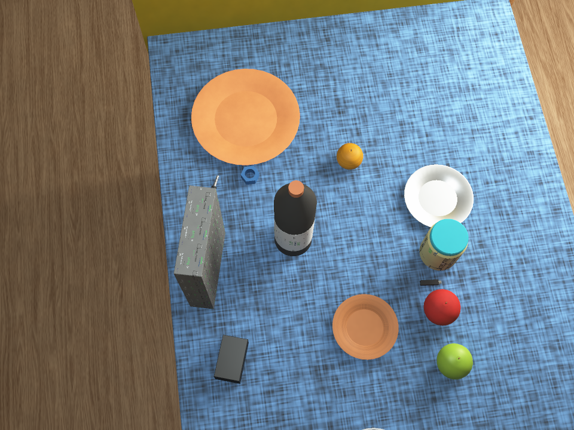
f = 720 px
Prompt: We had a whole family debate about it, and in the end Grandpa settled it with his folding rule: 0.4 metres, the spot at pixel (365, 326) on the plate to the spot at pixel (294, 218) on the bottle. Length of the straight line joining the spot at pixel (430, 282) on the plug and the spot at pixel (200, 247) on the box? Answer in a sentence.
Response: It comes to 0.7 metres.

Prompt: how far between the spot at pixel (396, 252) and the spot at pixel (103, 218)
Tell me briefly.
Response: 1.6 metres

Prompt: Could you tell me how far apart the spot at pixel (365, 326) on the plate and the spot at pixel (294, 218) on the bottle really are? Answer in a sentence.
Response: The answer is 0.4 metres.

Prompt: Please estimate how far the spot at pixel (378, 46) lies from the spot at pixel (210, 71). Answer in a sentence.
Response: It comes to 0.5 metres.

